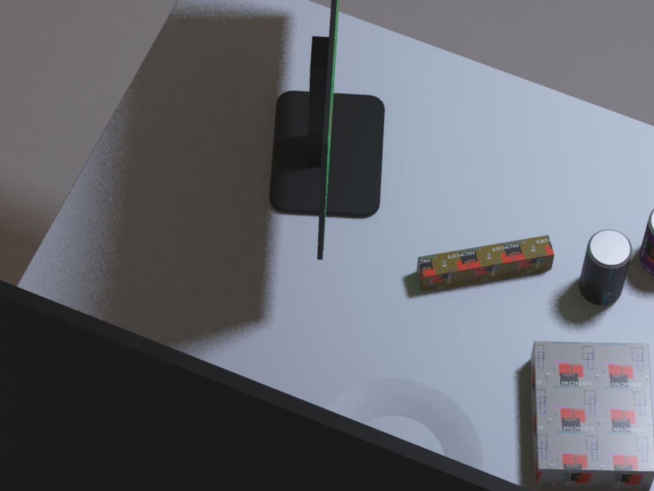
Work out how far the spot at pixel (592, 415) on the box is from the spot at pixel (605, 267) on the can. 0.22 m
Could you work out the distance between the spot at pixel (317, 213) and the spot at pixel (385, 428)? 0.37 m
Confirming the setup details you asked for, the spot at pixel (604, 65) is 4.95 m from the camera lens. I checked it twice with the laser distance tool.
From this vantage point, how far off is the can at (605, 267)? 3.63 m
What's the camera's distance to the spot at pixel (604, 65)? 4.95 m
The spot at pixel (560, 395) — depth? 3.59 m
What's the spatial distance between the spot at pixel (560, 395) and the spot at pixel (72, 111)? 1.6 m
